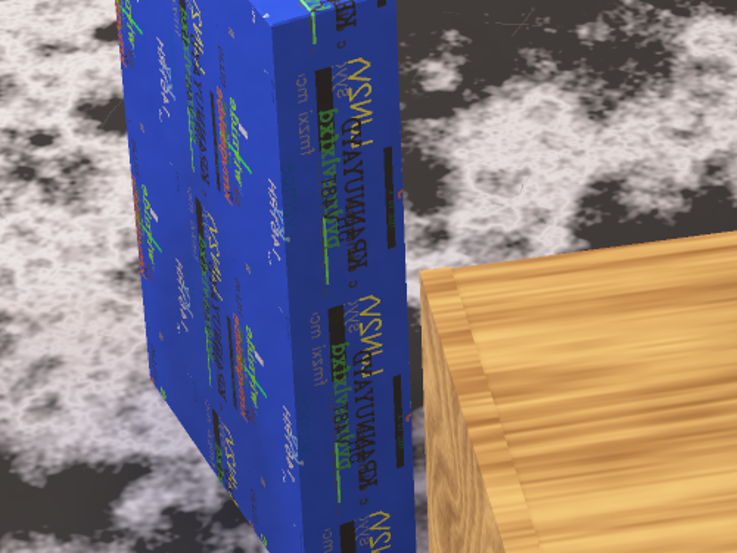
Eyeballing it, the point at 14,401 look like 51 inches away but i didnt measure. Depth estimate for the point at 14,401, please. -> About 63.6 inches.
